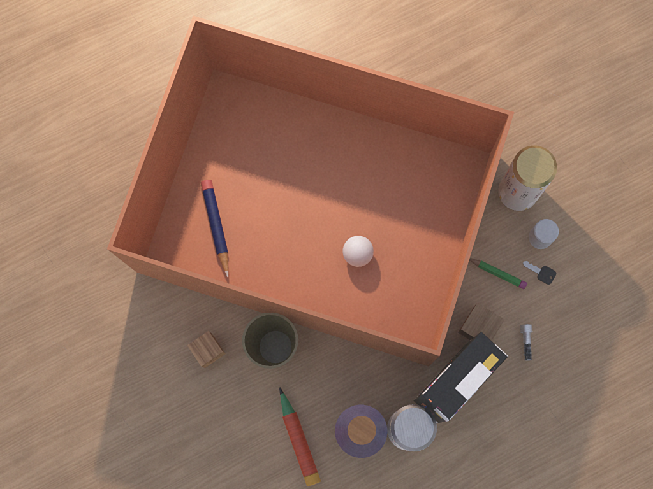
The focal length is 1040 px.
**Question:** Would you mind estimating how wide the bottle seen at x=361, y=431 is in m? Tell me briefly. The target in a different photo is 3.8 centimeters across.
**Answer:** Measured across, the bottle seen at x=361, y=431 comes to 0.058 m.

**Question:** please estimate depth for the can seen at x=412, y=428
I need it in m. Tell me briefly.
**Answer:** The distance between the lens and the can seen at x=412, y=428 is 1.193 m.

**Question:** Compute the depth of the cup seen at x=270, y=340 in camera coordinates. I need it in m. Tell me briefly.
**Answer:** The cup seen at x=270, y=340 is at a depth of 1.346 m.

